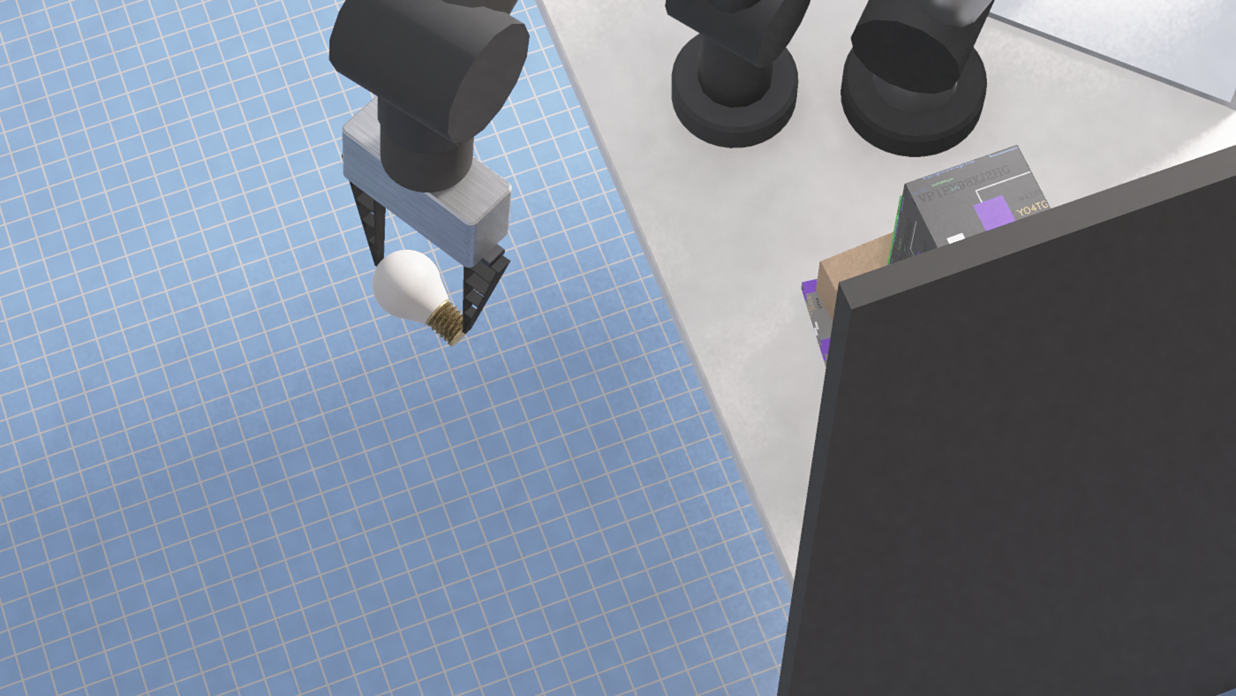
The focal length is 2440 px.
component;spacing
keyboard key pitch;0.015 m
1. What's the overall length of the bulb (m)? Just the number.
0.08
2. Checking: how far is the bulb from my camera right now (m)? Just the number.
1.81
